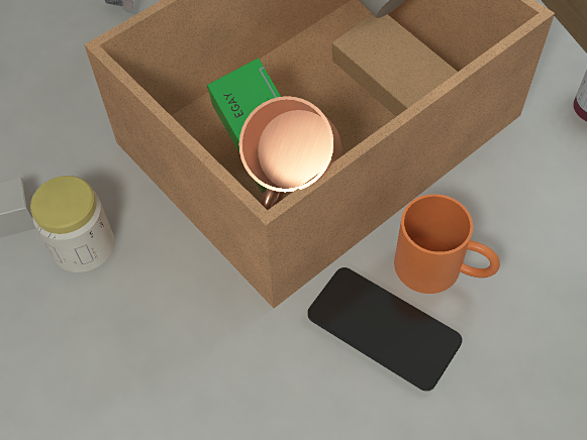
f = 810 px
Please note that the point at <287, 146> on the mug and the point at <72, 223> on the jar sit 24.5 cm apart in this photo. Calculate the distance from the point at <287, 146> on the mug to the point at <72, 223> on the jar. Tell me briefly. 24.5 cm
